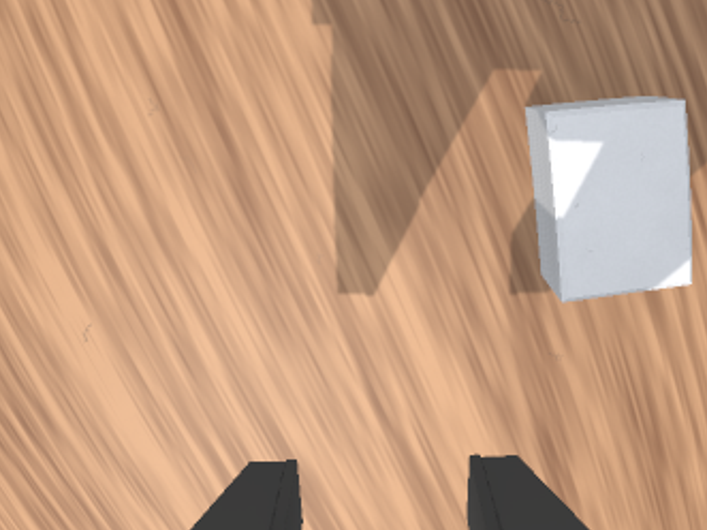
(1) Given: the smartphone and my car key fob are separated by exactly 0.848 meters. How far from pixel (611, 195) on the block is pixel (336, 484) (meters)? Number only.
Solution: 0.107
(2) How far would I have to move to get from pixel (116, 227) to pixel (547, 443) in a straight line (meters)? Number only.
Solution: 0.127
